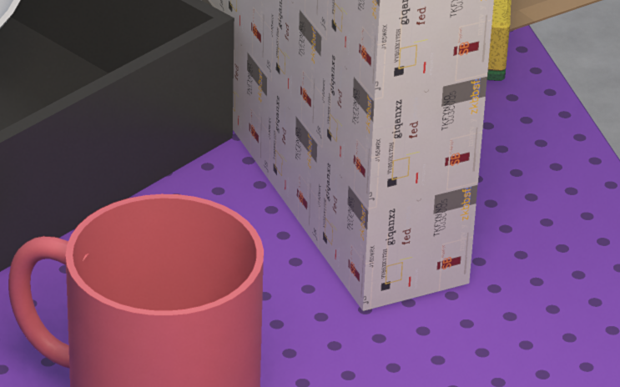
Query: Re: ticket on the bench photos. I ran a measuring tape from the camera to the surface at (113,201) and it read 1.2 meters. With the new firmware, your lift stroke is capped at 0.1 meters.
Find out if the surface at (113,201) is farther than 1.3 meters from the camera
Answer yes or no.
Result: No.
